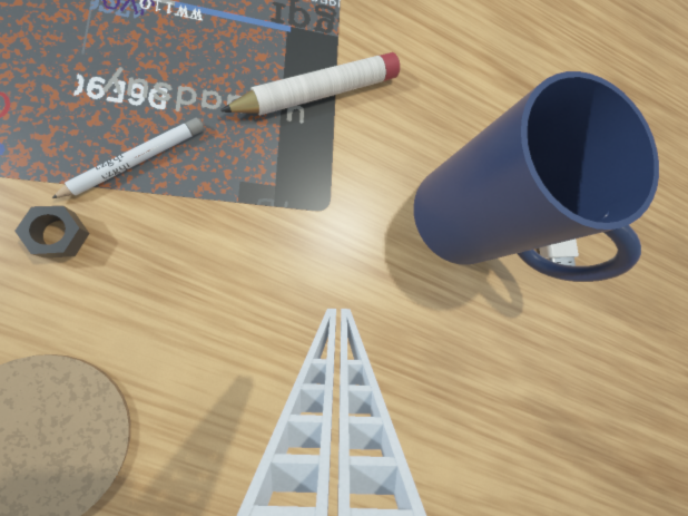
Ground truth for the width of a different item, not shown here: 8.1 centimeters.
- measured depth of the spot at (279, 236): 23.6 centimeters
